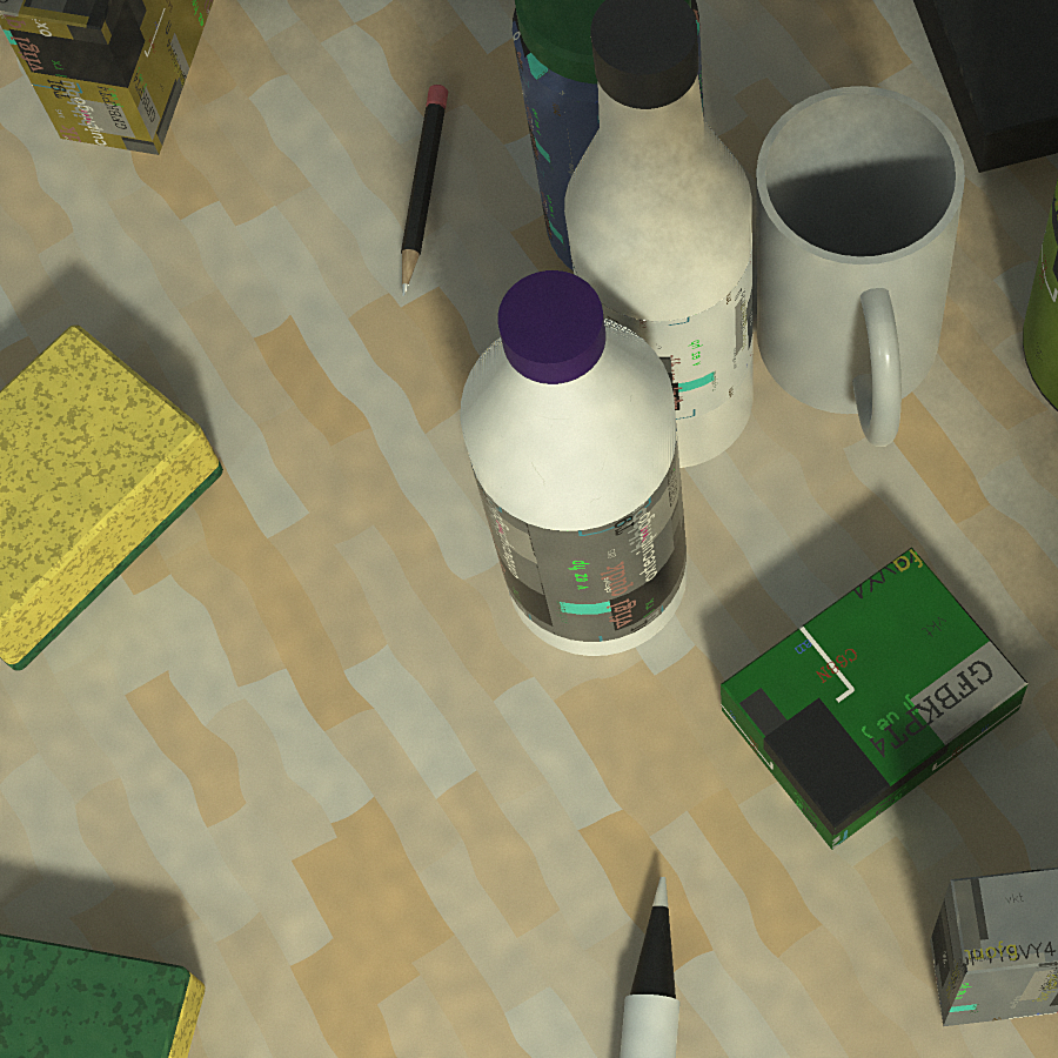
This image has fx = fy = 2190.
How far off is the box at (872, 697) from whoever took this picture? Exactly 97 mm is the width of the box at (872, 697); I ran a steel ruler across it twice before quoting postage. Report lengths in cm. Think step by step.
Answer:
Actual size ≈ 9.7 cm (from the question)
Opposite edges: (770, 771), (972, 620)
Size in pixels = √((972 - 770)² + (771 - 620)²) = 252 px
Depth = focal length × actual size / size in pixels = 2190 × 9.7 / 252 = 84.3 cm
